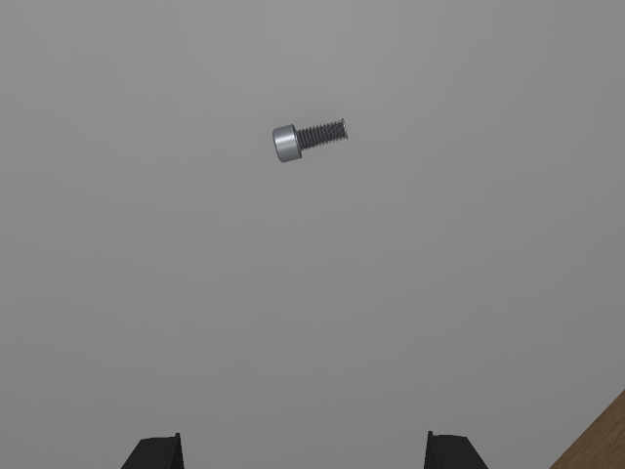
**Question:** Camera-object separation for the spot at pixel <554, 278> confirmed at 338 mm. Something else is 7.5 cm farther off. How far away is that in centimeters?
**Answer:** It works out to 41.3 cm.

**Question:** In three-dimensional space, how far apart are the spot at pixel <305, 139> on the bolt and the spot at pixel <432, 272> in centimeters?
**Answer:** Straight line: 11.5 cm.

